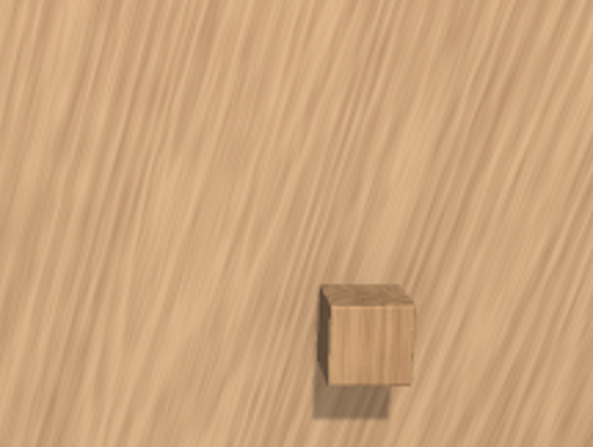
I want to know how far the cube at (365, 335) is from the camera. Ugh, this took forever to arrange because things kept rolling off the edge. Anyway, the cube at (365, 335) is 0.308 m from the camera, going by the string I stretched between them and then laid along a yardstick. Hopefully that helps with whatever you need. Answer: 0.308 m.
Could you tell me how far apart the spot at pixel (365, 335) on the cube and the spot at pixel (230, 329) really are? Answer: 0.056 m.
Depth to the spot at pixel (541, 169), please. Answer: 0.335 m.
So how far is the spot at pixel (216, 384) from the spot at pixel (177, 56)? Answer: 0.126 m.
